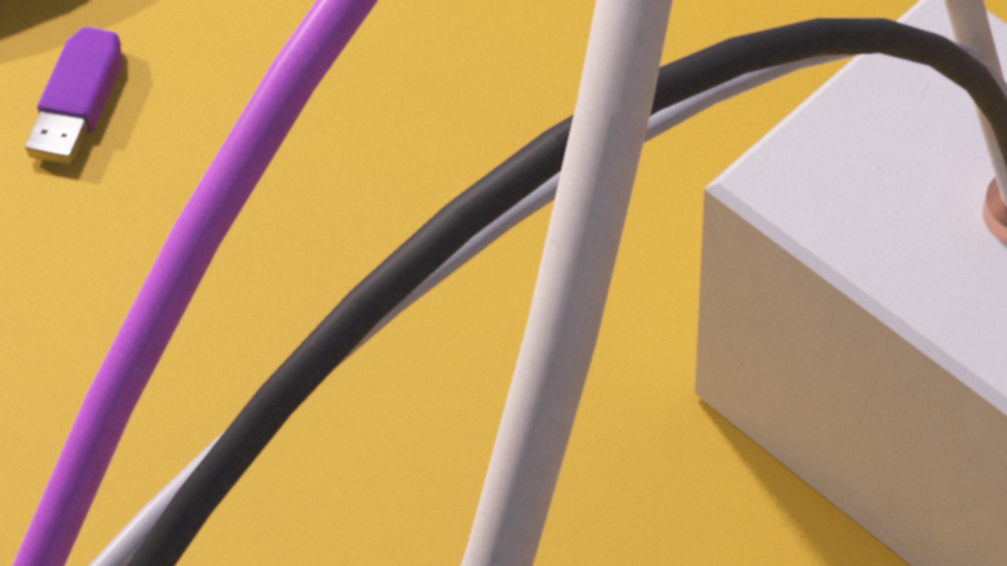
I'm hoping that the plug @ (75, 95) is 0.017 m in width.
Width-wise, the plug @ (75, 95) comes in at 0.016 m.
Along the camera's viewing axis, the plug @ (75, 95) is 0.561 m out.
